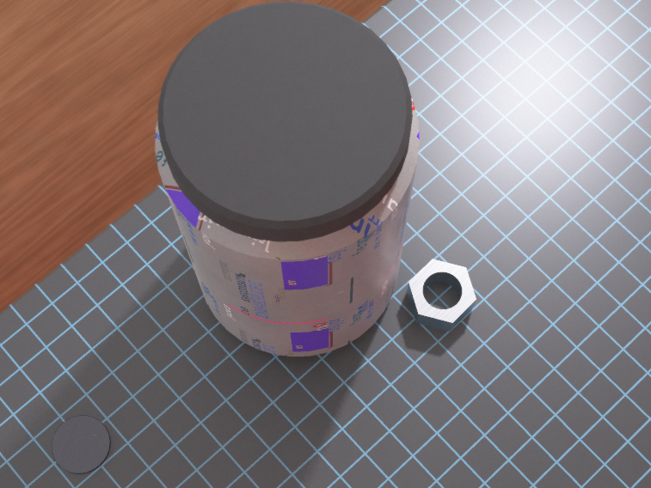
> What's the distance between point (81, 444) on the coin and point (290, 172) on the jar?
Roughly 18.2 centimetres
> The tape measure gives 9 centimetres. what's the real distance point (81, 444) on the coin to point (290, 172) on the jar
9 centimetres
